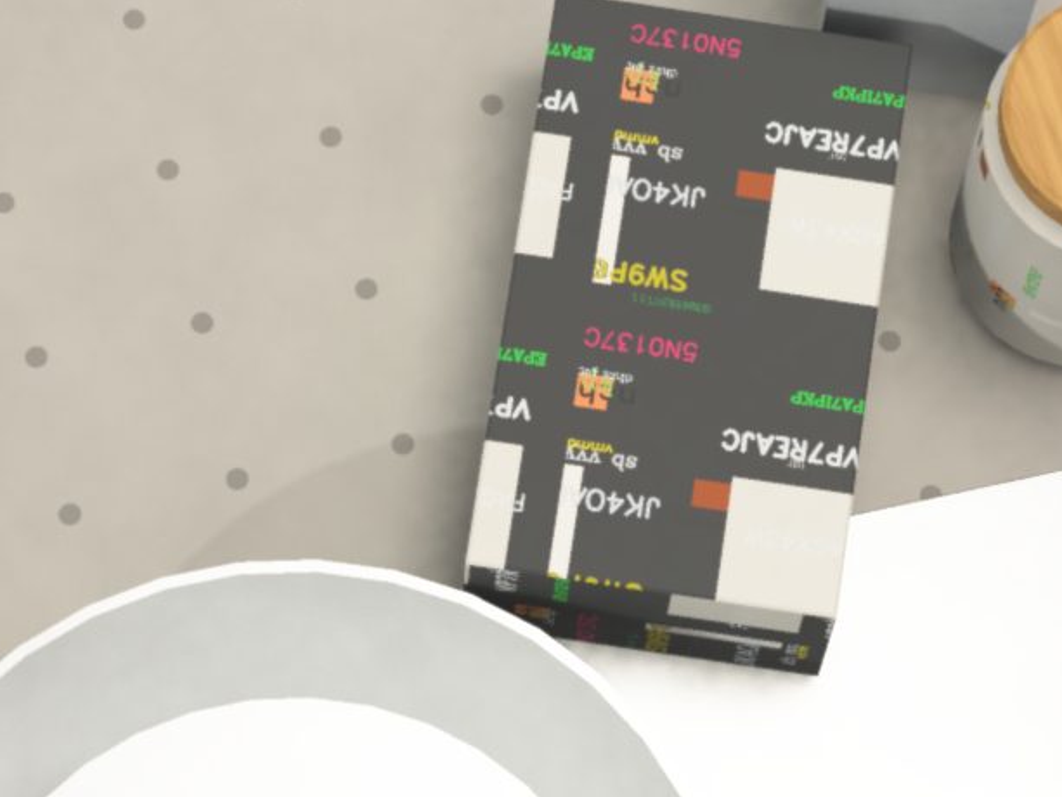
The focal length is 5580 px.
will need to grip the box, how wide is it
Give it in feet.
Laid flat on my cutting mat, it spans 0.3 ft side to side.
0.3 ft

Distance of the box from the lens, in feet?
4.5 ft

